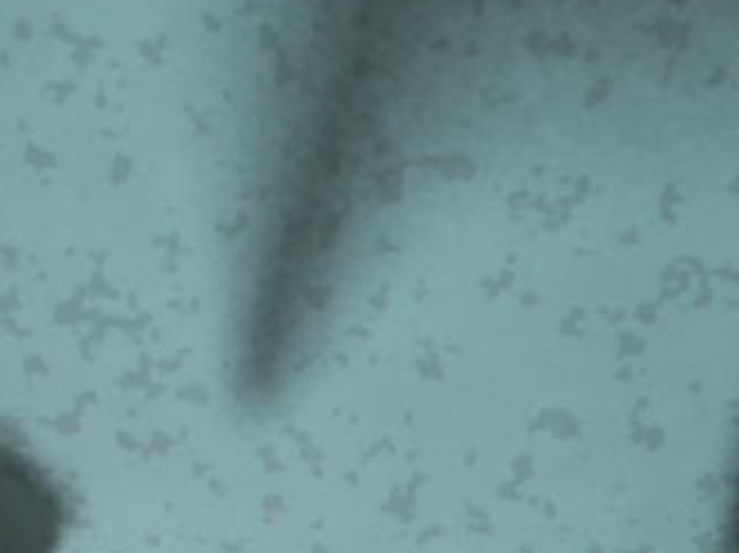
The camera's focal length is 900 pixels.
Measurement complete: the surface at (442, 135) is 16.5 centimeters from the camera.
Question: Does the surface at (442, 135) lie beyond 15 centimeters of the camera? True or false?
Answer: True

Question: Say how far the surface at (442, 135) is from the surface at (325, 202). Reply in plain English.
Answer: 2.5 centimeters

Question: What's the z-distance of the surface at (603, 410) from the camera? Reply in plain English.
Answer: 17.9 centimeters from the camera.

